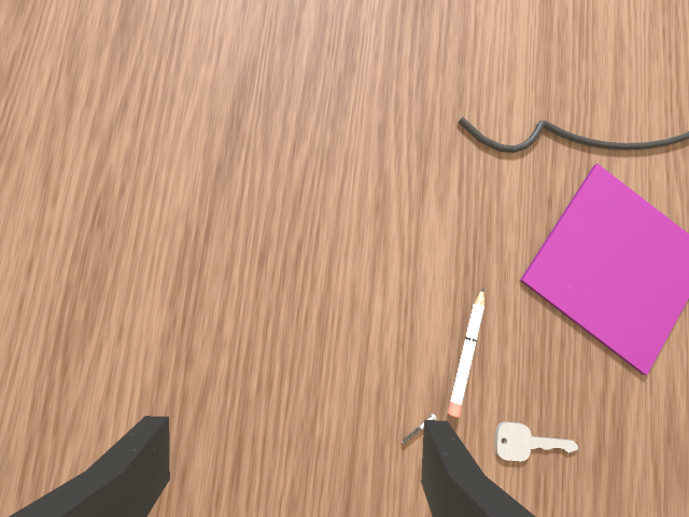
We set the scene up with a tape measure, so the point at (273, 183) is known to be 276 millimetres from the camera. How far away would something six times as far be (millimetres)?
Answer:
1656 millimetres
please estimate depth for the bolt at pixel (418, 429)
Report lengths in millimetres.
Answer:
261 millimetres
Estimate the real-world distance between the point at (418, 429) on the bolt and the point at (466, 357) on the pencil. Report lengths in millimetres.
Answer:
55 millimetres
